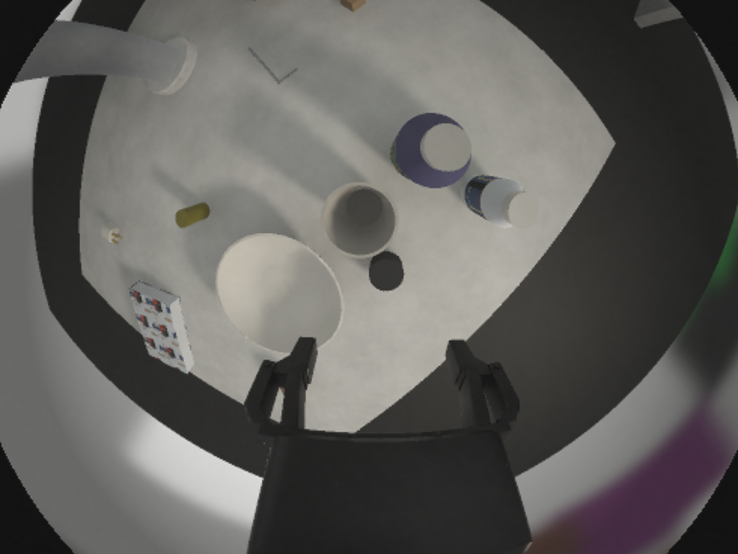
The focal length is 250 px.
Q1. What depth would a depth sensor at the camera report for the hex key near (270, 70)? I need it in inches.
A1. 8.2 inches

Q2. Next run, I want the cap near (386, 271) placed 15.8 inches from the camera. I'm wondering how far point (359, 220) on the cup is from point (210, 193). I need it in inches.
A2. 8 inches

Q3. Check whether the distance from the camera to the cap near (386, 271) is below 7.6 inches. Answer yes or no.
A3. No

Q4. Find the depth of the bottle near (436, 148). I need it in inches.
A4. 5.2 inches

